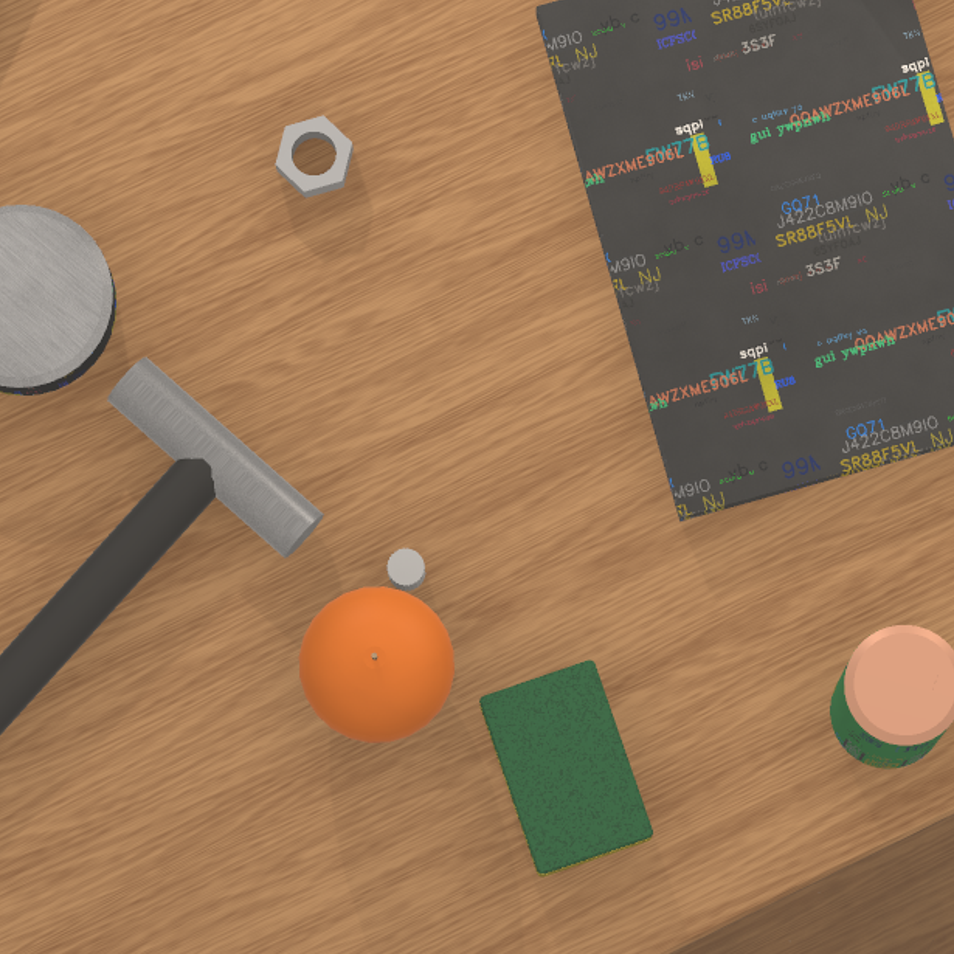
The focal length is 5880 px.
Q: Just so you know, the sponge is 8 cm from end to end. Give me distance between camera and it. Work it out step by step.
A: True size = 8.0 cm, as given
Edges: (535, 678), (596, 857)
Size in pixels = √((596 − 535)² + (857 − 678)²) = 189 px
Depth = focal length × true size ÷ size in pixels = 5880 × 8.0 ÷ 189 = 248.9 cm
